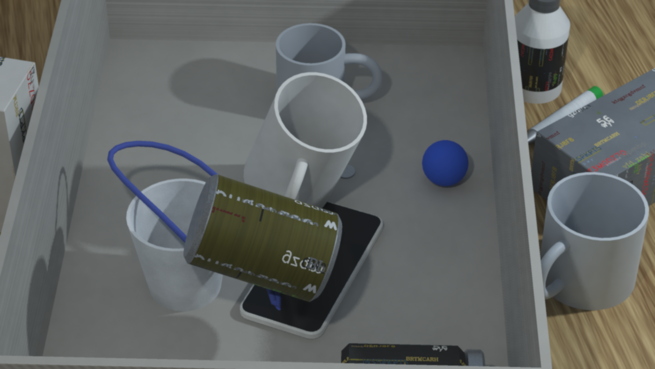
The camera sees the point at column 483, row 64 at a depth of 160.1 cm.
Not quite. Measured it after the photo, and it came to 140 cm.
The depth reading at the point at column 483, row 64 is 140 cm.
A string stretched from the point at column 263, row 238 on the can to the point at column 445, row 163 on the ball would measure 24.2 cm.
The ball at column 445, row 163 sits 125.4 cm from the camera.
